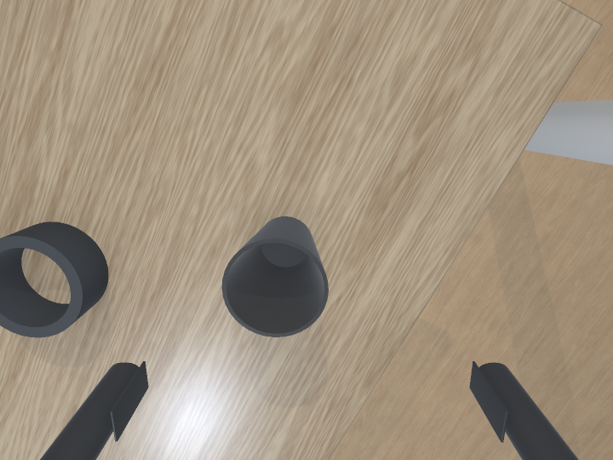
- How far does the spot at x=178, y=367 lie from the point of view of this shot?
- approximately 43.9 centimeters
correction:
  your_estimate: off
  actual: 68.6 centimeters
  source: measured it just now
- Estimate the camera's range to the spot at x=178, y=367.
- 68.6 centimeters
